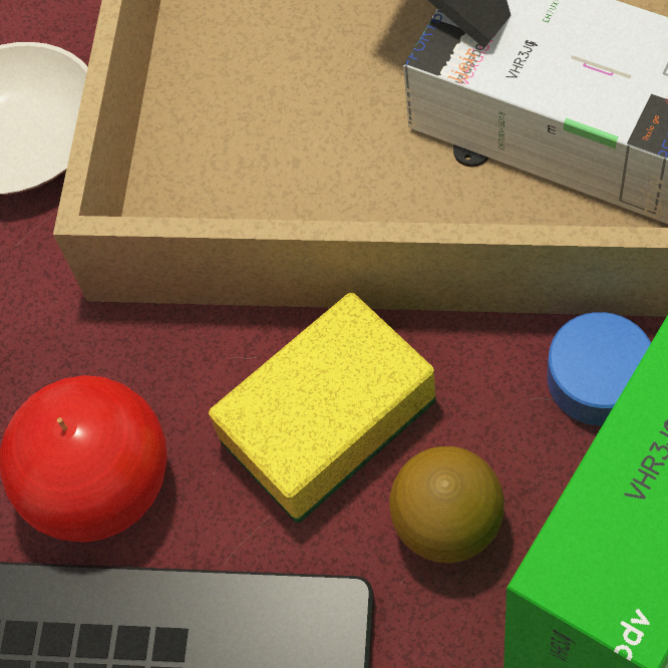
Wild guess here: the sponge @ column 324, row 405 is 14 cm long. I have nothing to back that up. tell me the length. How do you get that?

Depth ≈ 72.9 cm
Endpoints: (248, 472), (399, 337)
Span in pixels = √((399 − 248)² + (472 − 337)²) = 203 px
Focal length ≈ 1420 px
Actual span = depth × span in pixels / focal length = 72.9 × 203 / 1420 = 10.4 cm
